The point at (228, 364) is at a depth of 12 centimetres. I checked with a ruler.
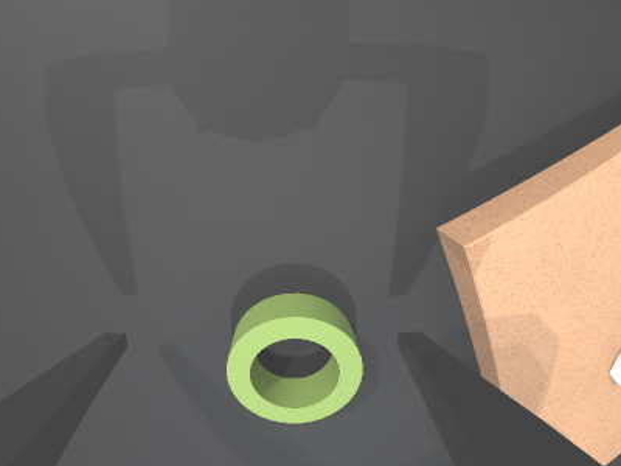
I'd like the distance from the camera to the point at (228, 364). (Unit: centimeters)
12 centimetres
